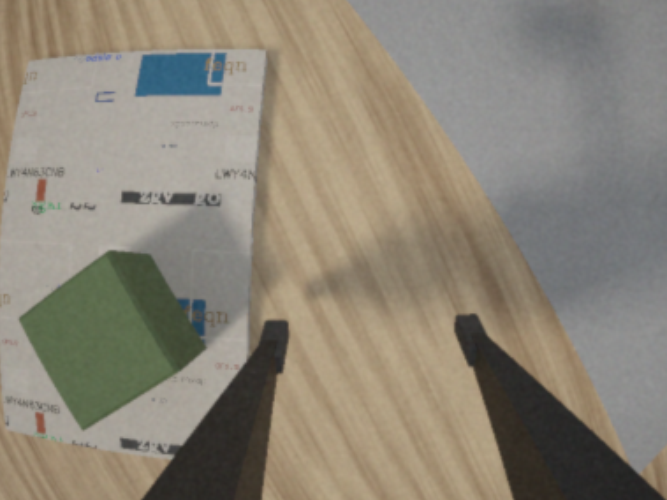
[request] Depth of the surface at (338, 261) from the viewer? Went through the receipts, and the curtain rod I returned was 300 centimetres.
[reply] It's roughly 19.2 centimetres from the lens.
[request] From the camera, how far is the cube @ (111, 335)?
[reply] The cube @ (111, 335) sits about 13.1 centimetres away.
